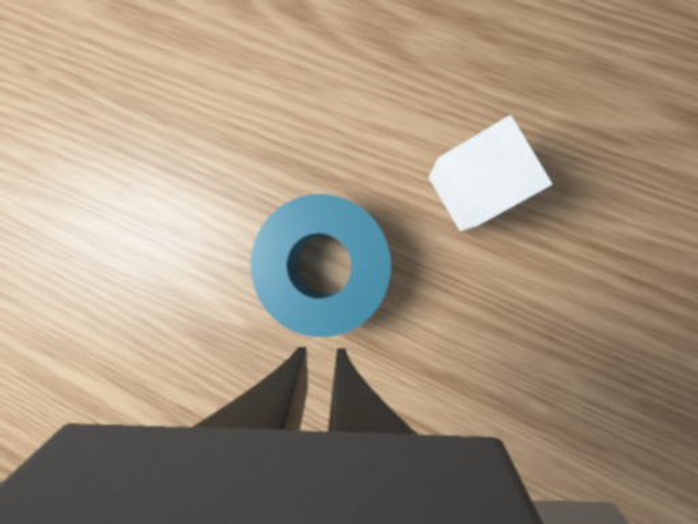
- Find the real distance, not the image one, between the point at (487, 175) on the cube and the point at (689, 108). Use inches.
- Approximately 4.3 inches.
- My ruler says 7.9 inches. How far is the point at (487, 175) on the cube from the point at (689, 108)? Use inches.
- 7.9 inches.
